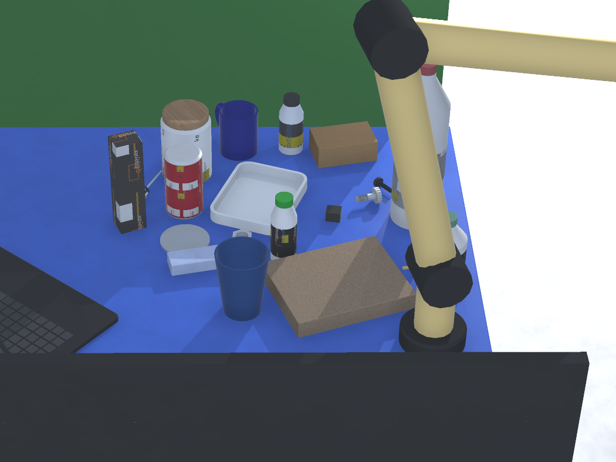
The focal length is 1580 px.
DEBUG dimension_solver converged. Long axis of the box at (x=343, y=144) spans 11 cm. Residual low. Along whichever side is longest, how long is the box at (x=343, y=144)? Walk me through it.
True size = 11.0 cm (given)
No estimate is needed, so the answer is 11.0 cm.
